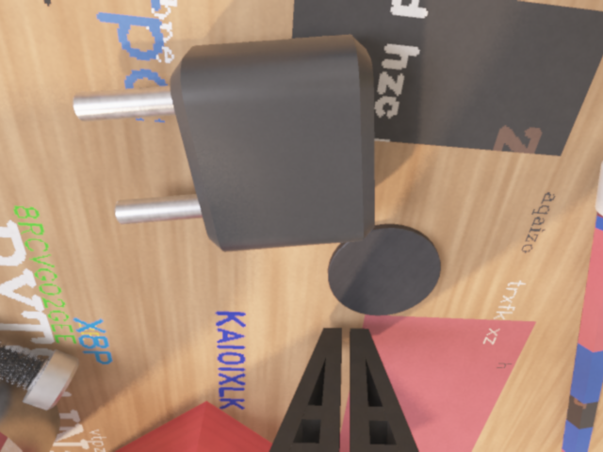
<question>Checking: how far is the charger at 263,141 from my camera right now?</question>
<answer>around 7 cm</answer>
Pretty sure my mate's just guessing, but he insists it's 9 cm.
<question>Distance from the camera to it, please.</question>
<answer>around 7 cm</answer>
